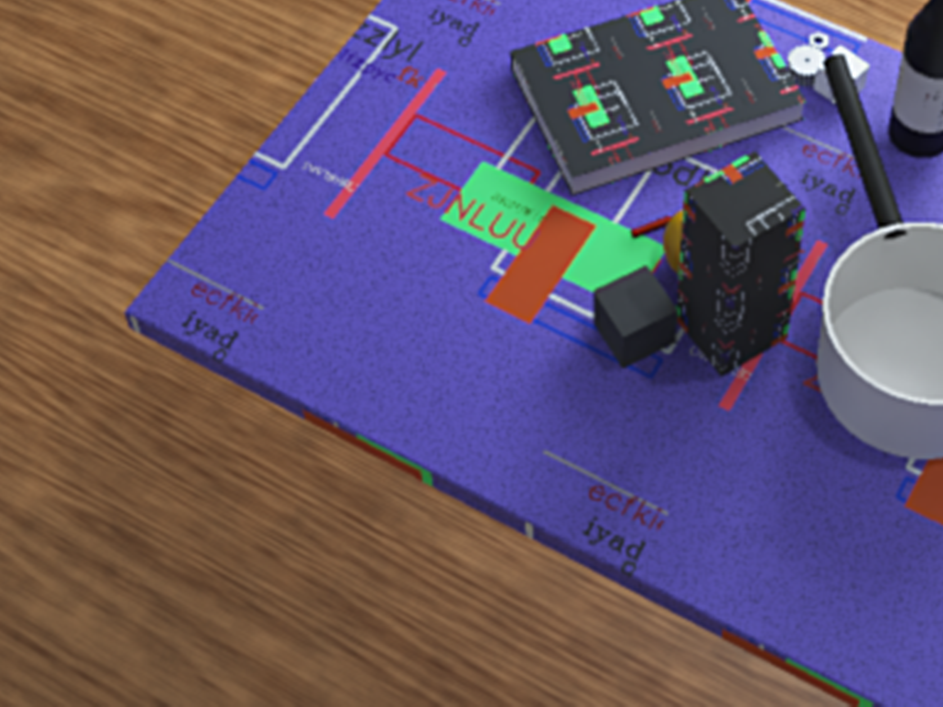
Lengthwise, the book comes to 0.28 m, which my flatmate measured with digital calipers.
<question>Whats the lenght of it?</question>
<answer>It's 0.28 m long.</answer>
